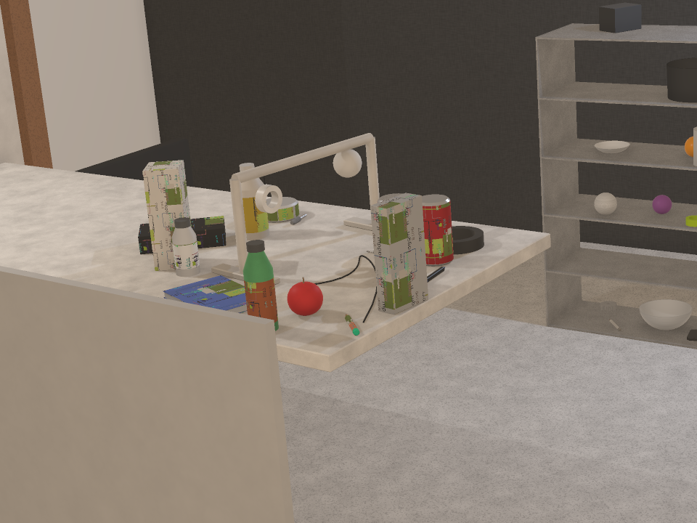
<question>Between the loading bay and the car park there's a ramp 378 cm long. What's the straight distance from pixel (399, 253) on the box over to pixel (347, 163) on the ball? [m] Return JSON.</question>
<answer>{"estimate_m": 0.43}</answer>
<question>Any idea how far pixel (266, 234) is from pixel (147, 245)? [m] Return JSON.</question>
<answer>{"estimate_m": 0.24}</answer>
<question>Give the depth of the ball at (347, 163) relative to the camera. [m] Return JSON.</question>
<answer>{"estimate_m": 2.75}</answer>
